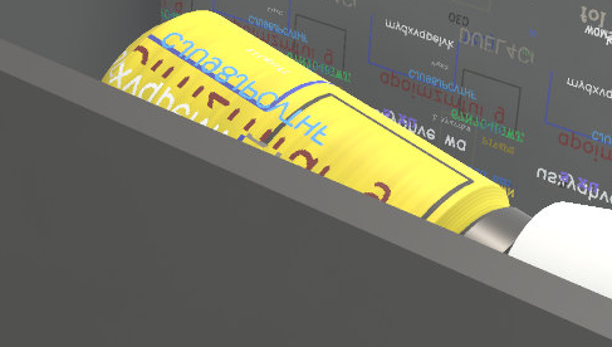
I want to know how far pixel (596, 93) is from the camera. Roughly 506 mm.
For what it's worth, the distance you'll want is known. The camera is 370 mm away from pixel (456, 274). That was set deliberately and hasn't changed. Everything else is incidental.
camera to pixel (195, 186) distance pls Depth: 412 mm.
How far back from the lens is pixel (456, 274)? From what you told me, 370 mm.
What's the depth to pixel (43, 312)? Depth: 472 mm.
